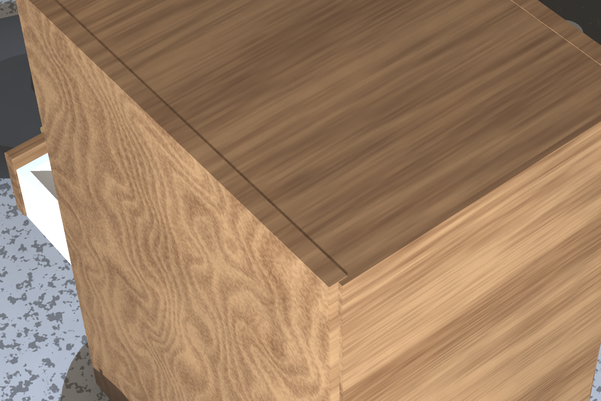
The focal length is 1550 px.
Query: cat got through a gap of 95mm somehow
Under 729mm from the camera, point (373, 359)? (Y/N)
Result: N.
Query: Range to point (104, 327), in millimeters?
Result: The camera is 1197mm from point (104, 327).
